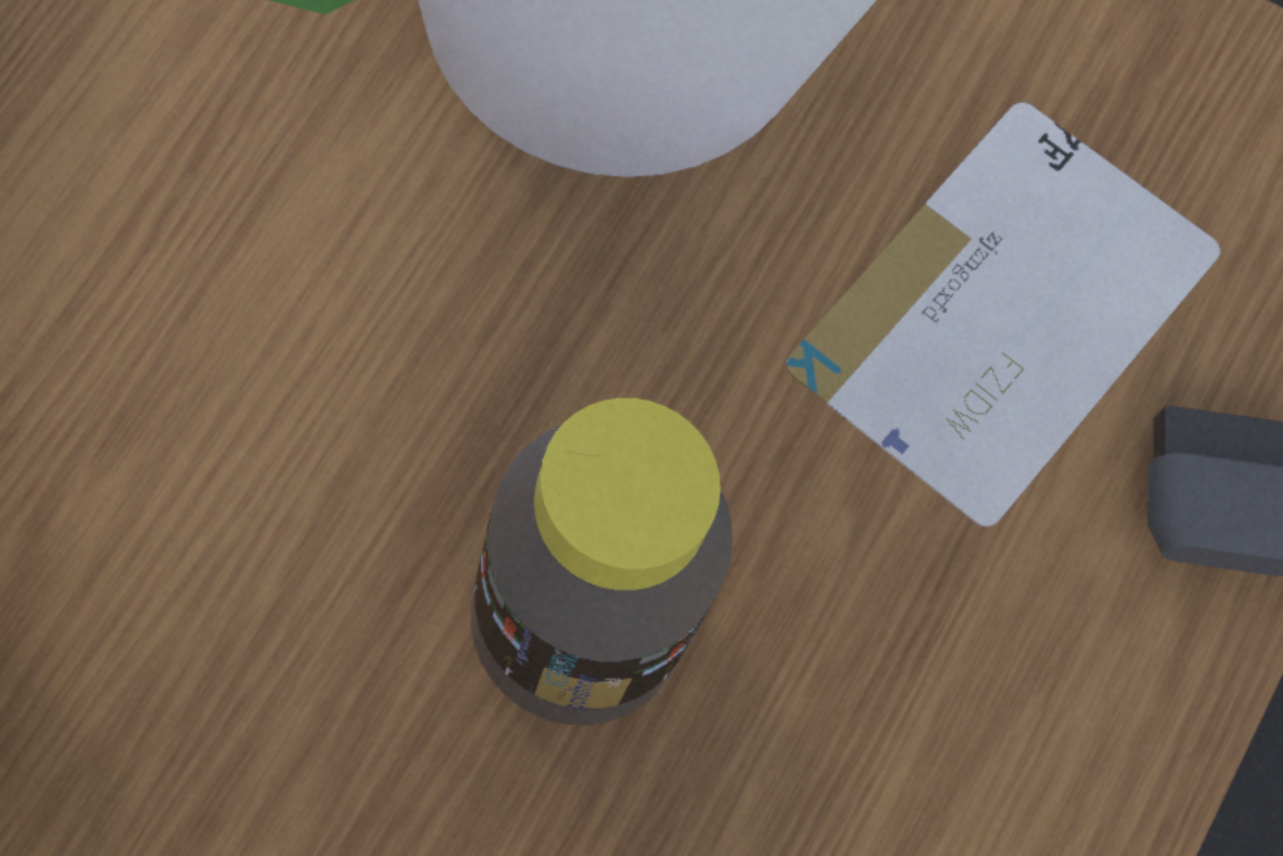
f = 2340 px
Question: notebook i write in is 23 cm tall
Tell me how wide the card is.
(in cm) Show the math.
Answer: Depth ≈ 49.8 cm
Endpoints: (906, 227), (1105, 393)
Size in the image = √((1105 - 906)² + (393 - 227)²) = 259 px
Real size = depth × size in the image / focal length = 49.8 × 259 / 2340 = 5.5 cm
